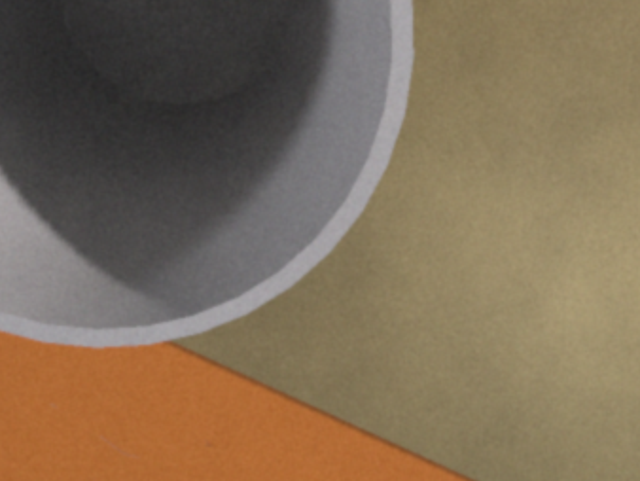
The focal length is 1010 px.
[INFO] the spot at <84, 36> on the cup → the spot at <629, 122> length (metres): 0.141
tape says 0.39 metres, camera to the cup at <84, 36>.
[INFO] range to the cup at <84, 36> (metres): 0.39
